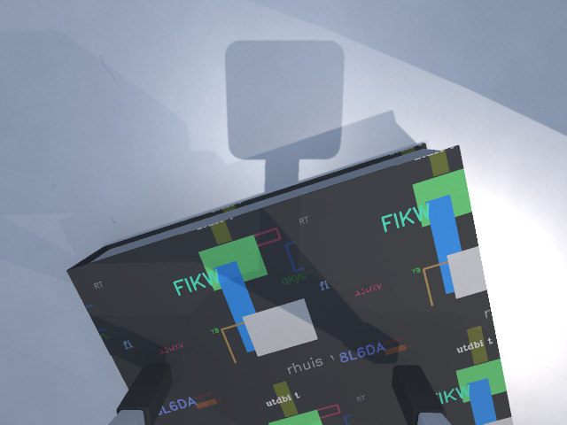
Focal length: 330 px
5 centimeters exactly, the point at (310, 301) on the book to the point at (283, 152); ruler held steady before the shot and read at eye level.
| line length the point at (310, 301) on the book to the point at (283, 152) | 5 centimeters |
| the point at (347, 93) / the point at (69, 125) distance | 9 centimeters |
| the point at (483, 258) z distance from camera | 12 centimeters |
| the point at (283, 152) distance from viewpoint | 11 centimeters |
